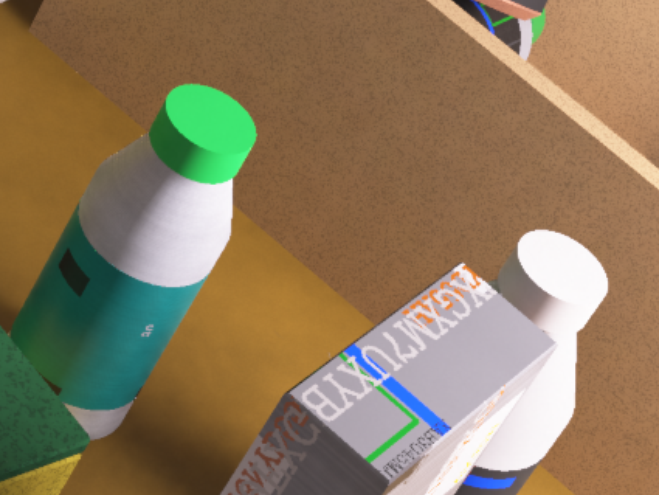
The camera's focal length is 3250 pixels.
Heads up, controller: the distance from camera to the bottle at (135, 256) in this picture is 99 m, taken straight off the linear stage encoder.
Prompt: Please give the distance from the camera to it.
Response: That 99 m doesn't fit this picture. I'd estimate 99.1 centimeters.

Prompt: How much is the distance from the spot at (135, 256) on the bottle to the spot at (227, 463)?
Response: ~10.6 centimeters

